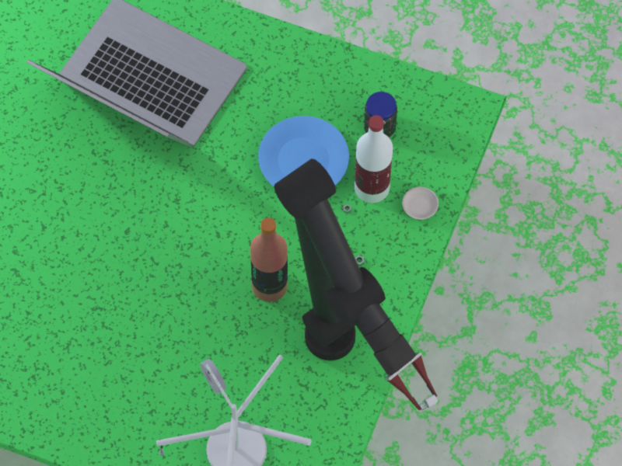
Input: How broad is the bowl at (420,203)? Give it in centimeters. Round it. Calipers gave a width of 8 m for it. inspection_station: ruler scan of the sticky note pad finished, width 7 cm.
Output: That 8 m doesn't fit this picture. I'd estimate 8 cm.
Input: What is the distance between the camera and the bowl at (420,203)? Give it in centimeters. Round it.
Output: It's about 517 cm away.
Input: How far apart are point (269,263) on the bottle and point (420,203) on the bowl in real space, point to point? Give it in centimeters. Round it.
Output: approx 44 cm
